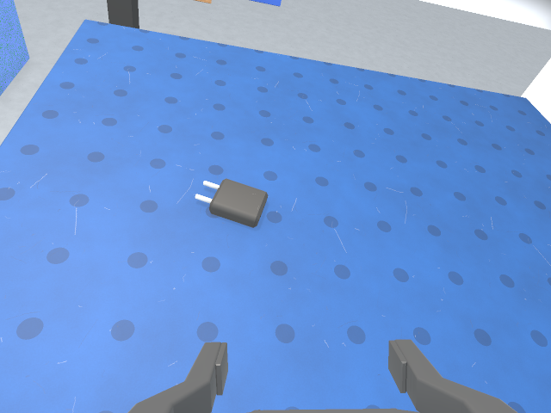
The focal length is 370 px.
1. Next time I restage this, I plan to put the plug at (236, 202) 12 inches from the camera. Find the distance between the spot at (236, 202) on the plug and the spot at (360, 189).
5.7 inches
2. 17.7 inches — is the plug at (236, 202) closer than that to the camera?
yes
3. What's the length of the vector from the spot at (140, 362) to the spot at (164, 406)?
5.3 inches
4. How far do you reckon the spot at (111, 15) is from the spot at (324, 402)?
61.6 inches
